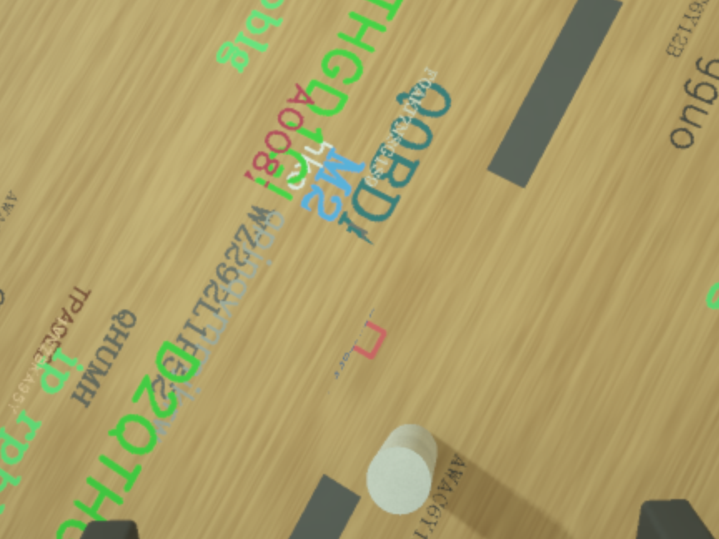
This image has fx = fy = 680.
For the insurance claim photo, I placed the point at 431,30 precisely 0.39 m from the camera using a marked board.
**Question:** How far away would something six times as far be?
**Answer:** 2.34 m

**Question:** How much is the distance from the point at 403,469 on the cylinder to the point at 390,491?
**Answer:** about 0.011 m

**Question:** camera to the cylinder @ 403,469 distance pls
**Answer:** about 0.302 m

